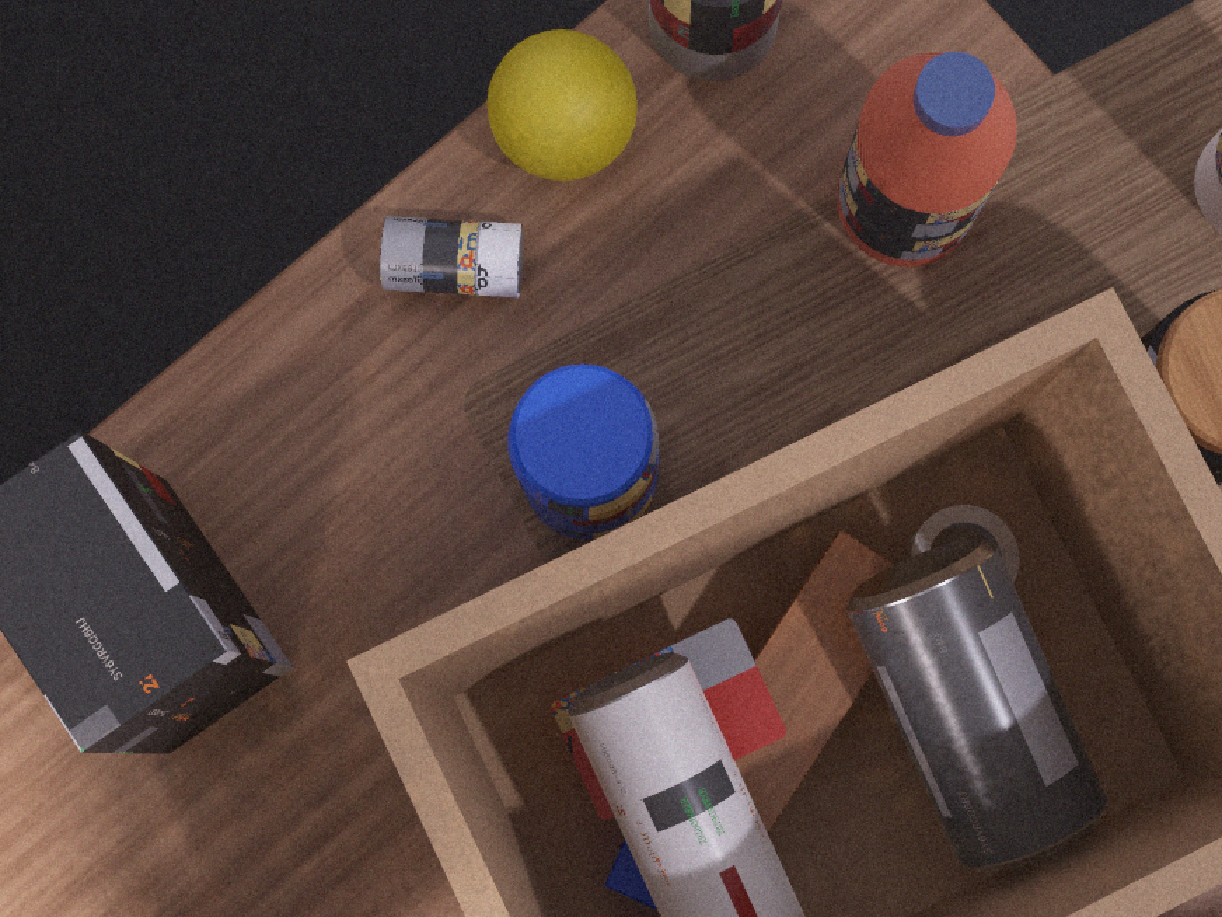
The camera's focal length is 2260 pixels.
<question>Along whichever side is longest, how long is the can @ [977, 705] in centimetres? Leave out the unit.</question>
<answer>13</answer>
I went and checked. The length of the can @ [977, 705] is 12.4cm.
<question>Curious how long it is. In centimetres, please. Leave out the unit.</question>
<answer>12.4</answer>
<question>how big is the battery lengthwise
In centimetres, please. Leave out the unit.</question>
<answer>5.9</answer>
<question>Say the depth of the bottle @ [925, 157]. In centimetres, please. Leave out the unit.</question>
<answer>84.8</answer>
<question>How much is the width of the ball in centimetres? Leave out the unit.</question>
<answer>6.1</answer>
